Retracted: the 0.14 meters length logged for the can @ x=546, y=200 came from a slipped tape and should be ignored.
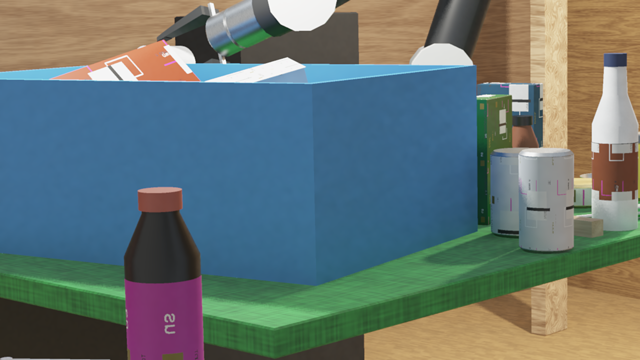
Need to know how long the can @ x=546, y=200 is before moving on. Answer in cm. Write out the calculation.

Distance from the camera ≈ 168.9 cm
Endpoints: (546, 148), (546, 253)
Size in pixels = 253 - 148 = 105 px
Focal length ≈ 1410 px
Physical size = distance from the camera * size in pixels / focal length = 168.9 * 105 / 1410 = 12.6 cm
